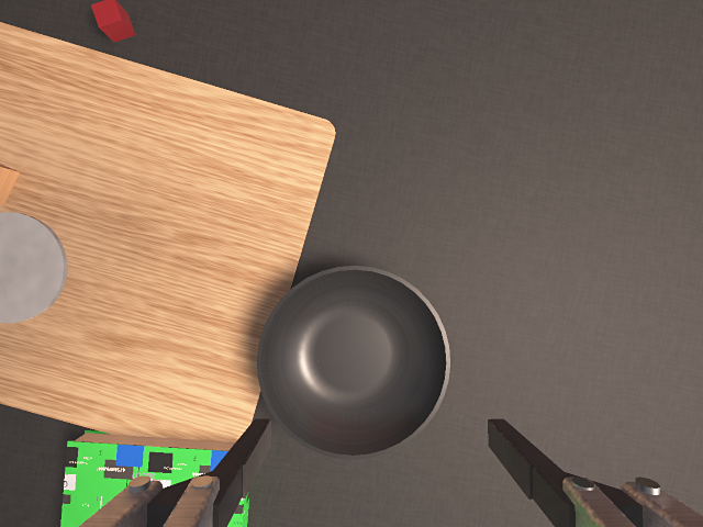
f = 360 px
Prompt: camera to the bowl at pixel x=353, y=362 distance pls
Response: 0.288 metres

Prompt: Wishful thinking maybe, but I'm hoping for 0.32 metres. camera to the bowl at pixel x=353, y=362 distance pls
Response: 0.288 metres

